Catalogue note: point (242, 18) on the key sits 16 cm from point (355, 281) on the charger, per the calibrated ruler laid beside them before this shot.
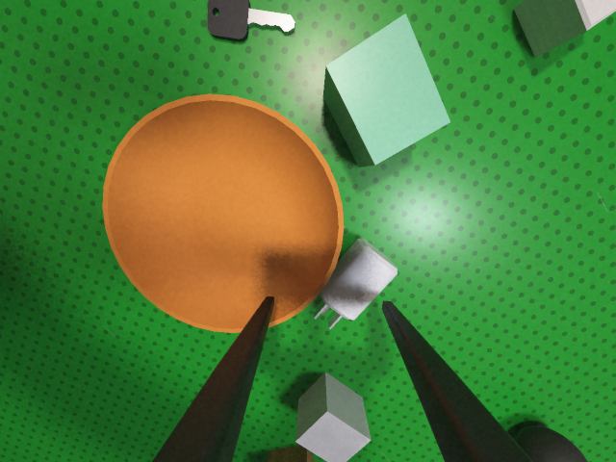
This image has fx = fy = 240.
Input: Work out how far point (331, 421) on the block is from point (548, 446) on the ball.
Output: It comes to 15.8 cm.
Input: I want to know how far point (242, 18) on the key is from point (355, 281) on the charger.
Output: From what you told me, 16 cm.
